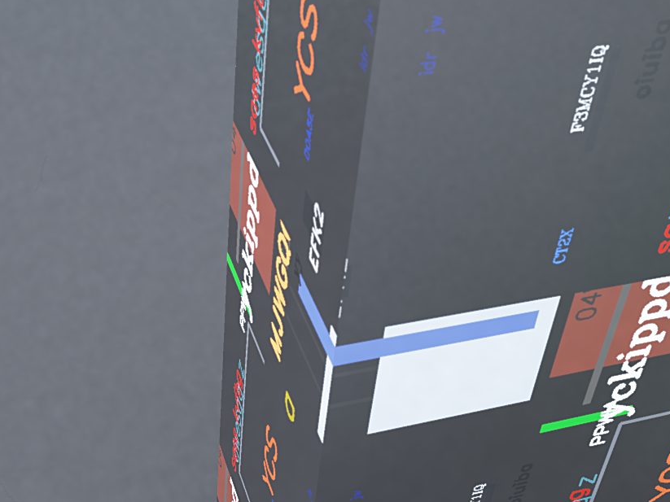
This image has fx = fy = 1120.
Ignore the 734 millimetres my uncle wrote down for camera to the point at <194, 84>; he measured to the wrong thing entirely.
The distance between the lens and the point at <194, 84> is 525 millimetres.
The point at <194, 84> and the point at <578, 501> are 340 millimetres apart.
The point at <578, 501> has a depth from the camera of 233 millimetres.
